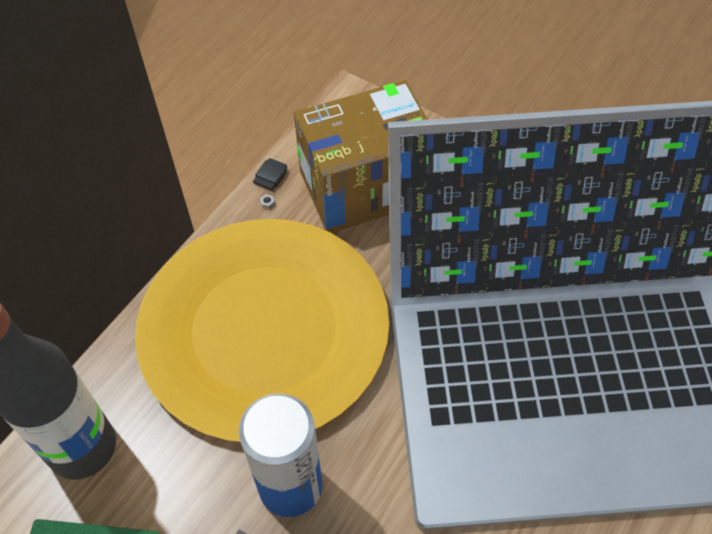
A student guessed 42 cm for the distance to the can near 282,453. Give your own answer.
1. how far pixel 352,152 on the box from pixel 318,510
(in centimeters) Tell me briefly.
About 31.6 cm.
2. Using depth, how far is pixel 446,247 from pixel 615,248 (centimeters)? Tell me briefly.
About 15.3 cm.
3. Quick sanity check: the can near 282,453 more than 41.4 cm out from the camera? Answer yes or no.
yes
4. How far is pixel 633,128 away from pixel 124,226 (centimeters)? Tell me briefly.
Roughly 92.7 cm in a straight line.
